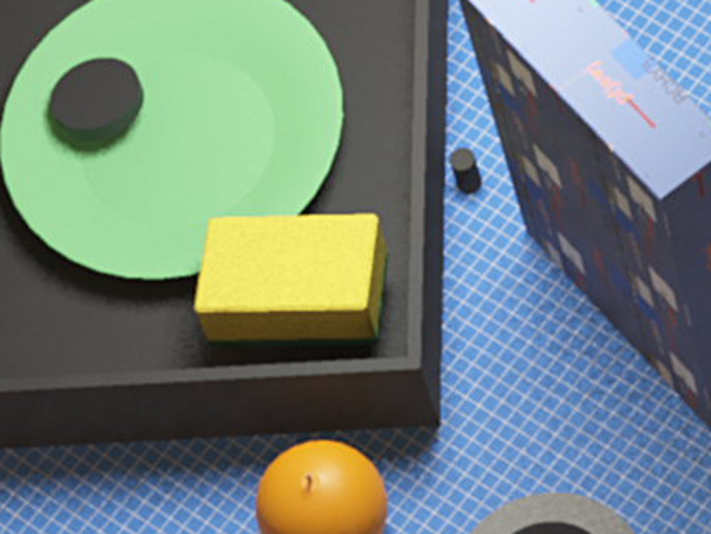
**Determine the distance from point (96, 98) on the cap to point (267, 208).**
0.13 m.

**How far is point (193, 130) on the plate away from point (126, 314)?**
0.13 m.

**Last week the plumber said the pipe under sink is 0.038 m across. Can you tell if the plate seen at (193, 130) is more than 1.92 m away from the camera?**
Yes.

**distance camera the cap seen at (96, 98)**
2.7 m.

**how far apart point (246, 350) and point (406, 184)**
0.14 m.

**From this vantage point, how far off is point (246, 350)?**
2.63 m.

